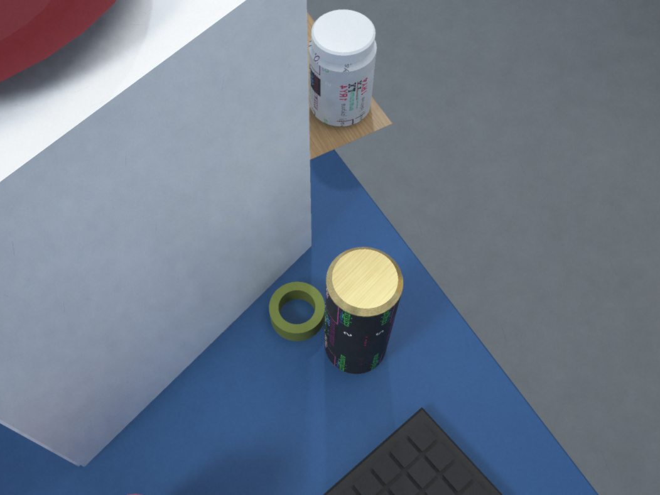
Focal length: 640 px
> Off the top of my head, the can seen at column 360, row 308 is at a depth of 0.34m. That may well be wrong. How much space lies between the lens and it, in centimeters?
42.9 centimetres or so.
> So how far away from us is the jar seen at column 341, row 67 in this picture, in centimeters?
About 59.5 centimetres from the camera.
